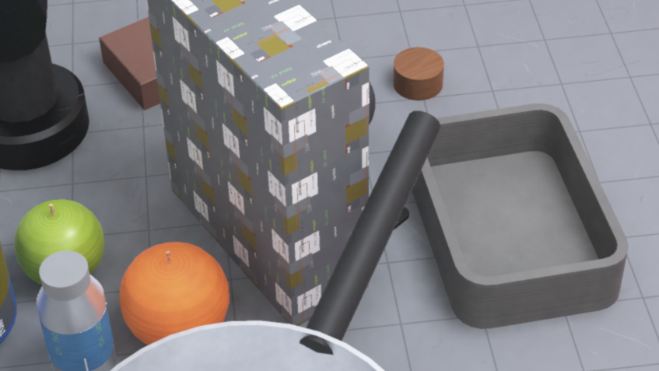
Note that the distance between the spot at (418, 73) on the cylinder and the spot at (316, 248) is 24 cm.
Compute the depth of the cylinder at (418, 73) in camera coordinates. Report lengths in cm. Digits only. 109.6
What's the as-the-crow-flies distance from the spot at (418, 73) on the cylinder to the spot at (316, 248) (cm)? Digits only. 24
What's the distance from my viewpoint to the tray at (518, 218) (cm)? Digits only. 101.2
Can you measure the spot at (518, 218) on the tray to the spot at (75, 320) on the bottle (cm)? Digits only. 33
